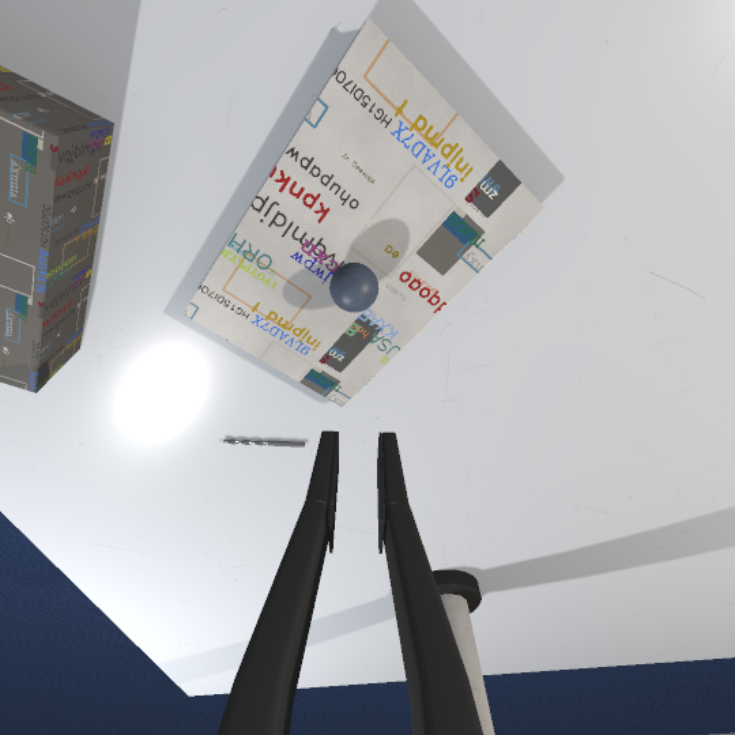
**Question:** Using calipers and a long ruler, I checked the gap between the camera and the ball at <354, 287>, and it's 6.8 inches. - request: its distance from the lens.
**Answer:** The stated value is 6.8 inches.

